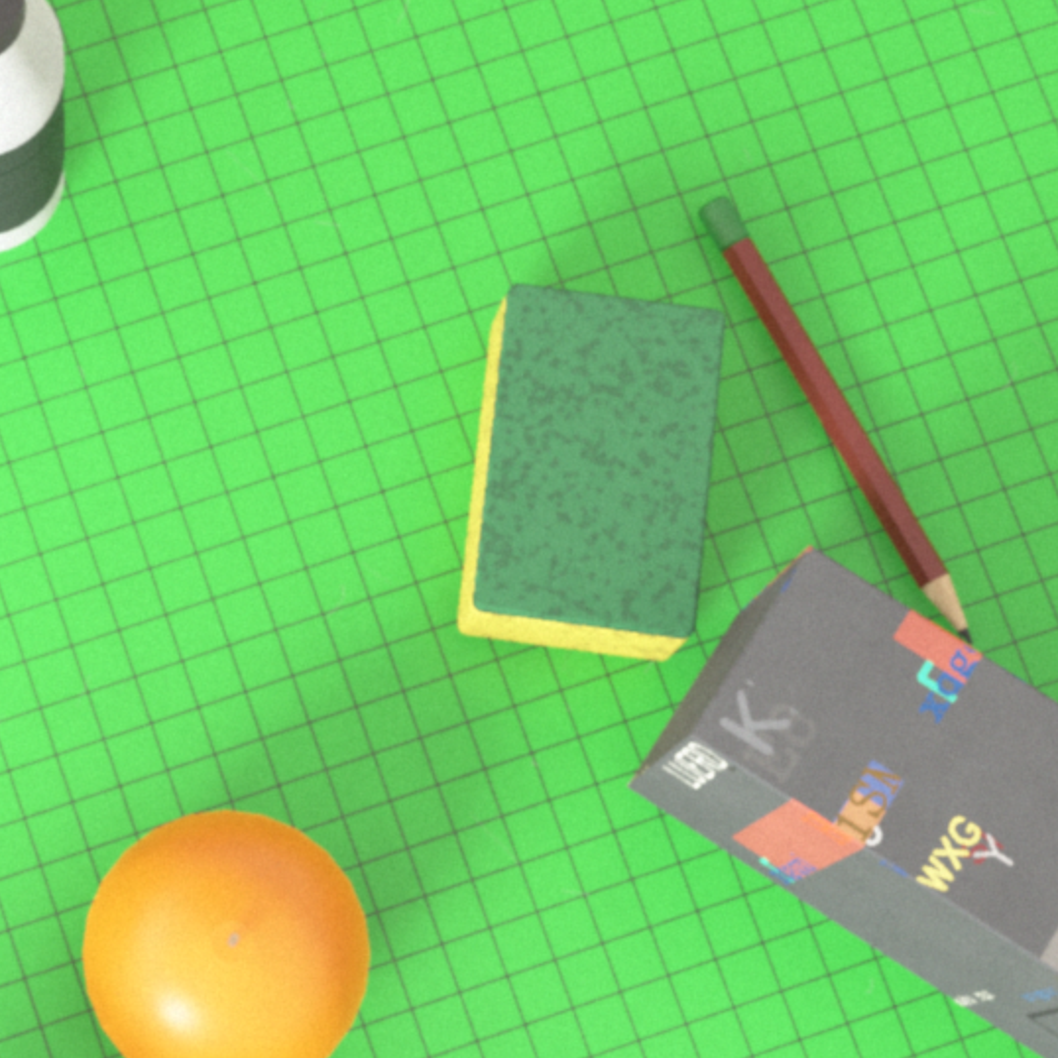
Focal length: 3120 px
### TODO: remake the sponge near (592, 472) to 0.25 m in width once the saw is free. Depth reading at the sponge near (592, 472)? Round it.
0.84 m

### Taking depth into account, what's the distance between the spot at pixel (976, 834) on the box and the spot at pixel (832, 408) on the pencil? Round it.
0.15 m

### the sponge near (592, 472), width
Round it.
0.06 m

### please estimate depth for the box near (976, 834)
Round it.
0.77 m

